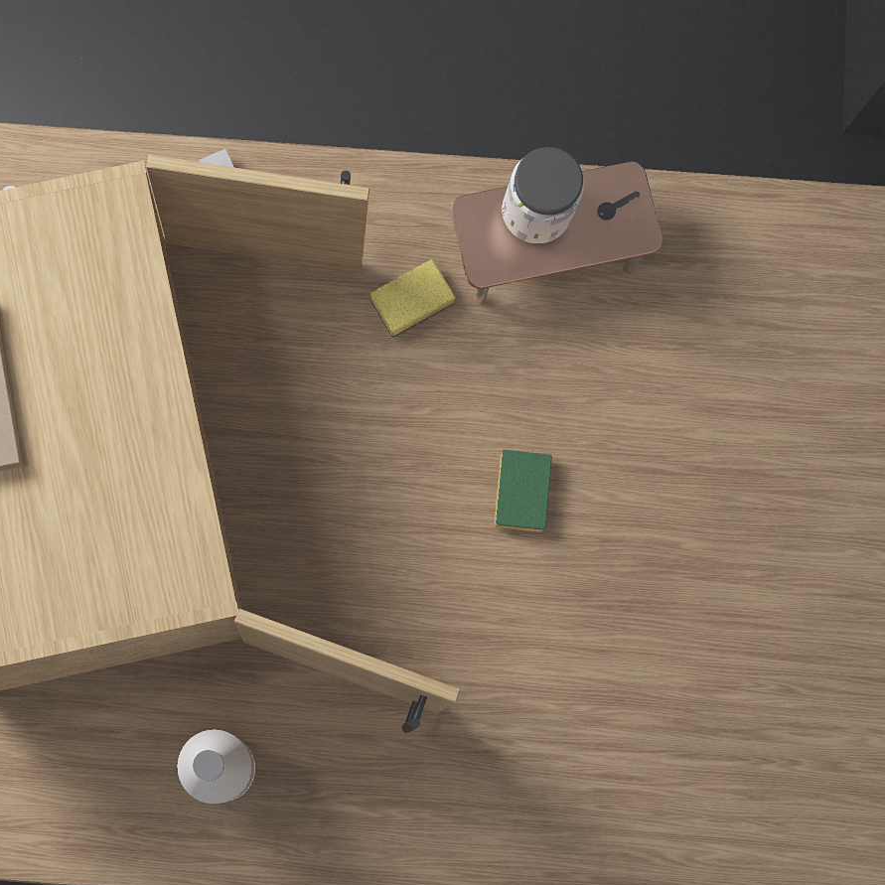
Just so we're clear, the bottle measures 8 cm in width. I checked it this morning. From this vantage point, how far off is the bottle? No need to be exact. Roughly 183 cm
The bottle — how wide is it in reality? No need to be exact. 8 cm
